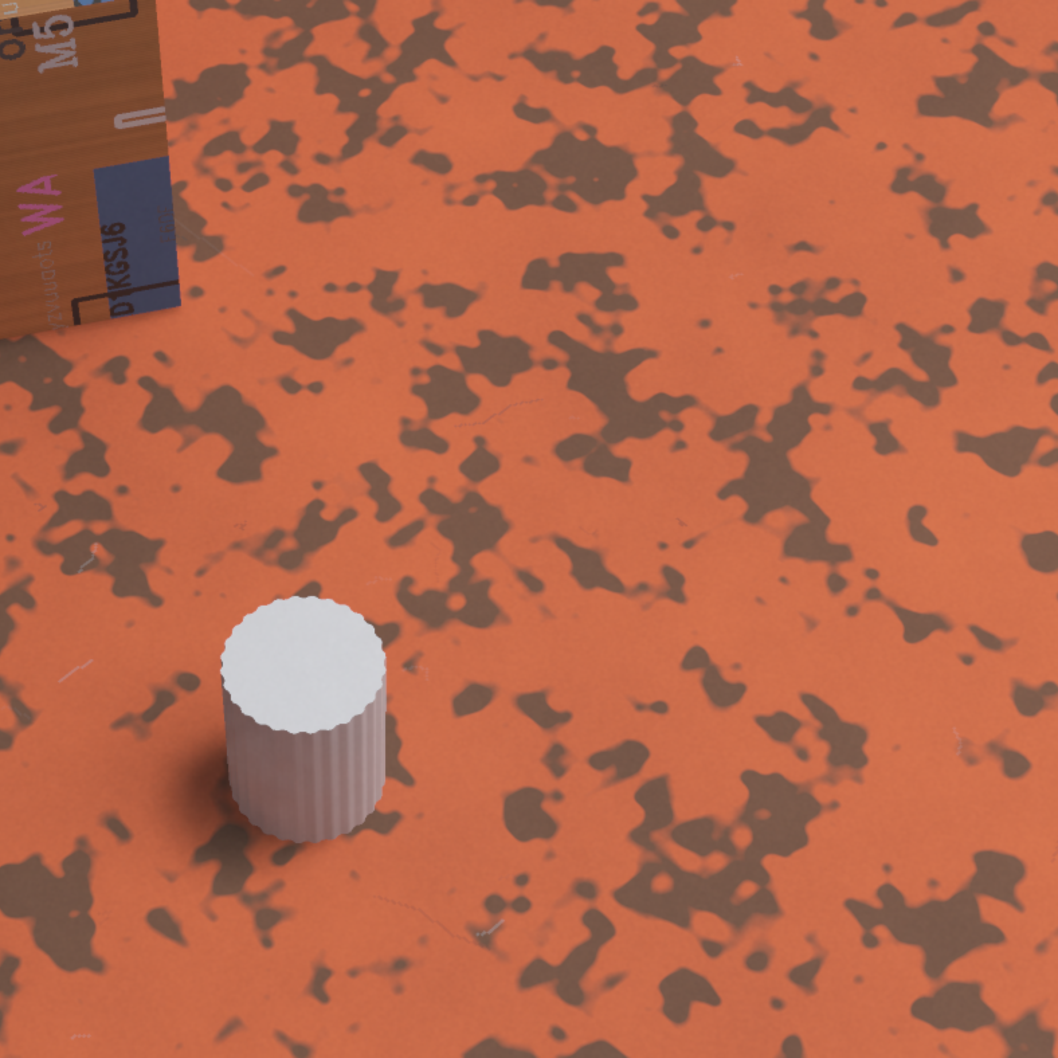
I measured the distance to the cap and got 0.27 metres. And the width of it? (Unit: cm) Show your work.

Depth ≈ 27.0 cm, as given
Opposite edges: (224, 719), (384, 719)
Span in the image = 384 − 224 = 160 px
Focal length ≈ 2730 px
Actual span = depth × span in the image / focal length = 27.0 × 160 / 2730 = 1.6 cm
